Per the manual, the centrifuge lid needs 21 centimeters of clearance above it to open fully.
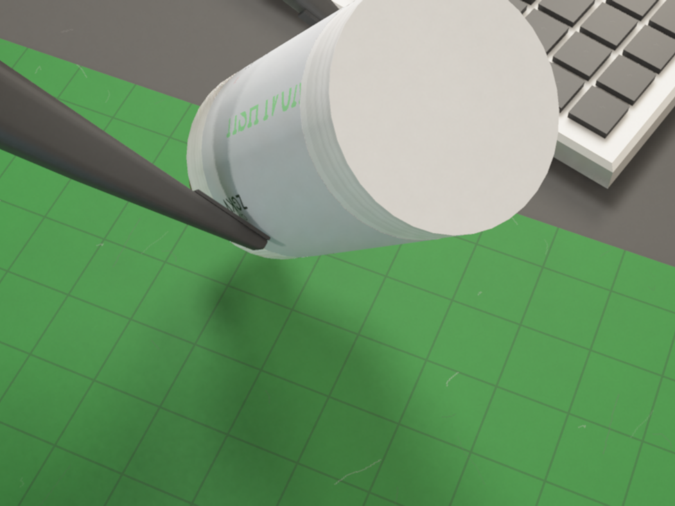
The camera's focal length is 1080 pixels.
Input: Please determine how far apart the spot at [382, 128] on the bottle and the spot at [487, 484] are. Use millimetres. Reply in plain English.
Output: Around 149 mm.
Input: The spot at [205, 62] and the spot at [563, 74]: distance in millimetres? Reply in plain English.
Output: Around 139 mm.
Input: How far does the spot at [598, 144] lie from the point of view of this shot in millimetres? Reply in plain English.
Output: Its depth is about 383 mm.
